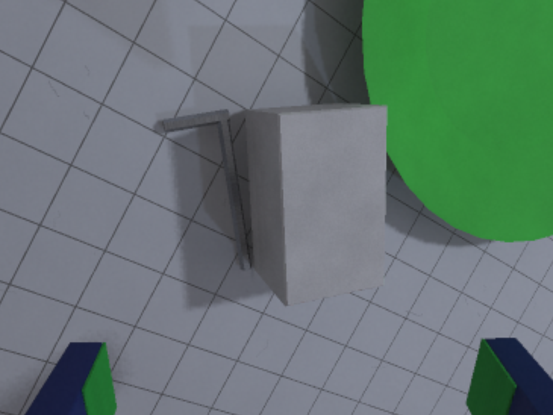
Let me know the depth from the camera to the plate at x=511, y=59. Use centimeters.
About 24.7 centimeters
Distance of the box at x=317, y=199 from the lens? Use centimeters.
About 17.9 centimeters
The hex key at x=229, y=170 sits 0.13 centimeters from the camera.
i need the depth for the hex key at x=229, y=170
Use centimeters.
Roughly 20.4 centimeters. The 0.13 centimeters figure must have the wrong number or unit.
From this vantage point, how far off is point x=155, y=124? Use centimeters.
About 19.3 centimeters
